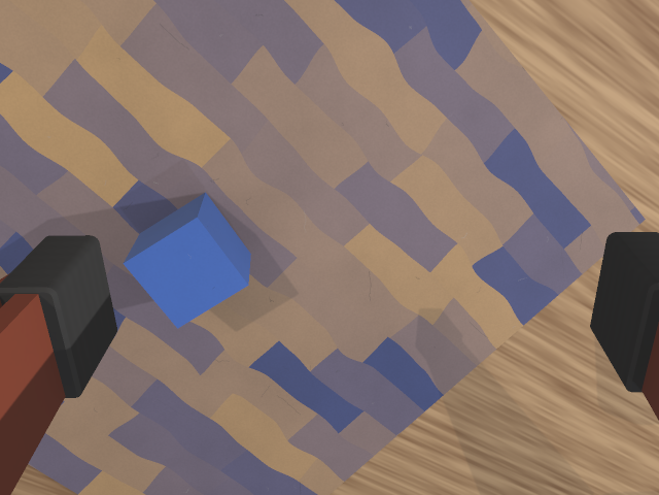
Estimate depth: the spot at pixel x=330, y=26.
22.4 centimetres.
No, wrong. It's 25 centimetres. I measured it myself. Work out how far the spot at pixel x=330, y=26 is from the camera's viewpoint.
25 centimetres.
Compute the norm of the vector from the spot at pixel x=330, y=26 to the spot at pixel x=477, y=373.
17.8 centimetres.
